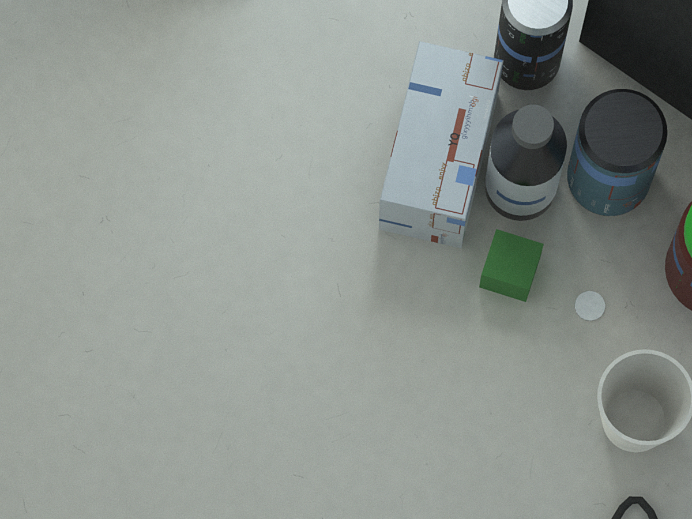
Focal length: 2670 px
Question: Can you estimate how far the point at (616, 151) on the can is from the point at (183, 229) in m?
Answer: 0.35 metres

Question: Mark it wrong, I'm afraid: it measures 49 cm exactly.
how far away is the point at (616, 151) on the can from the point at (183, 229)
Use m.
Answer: 0.49 metres

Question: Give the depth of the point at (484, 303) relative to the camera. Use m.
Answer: 2.89 metres

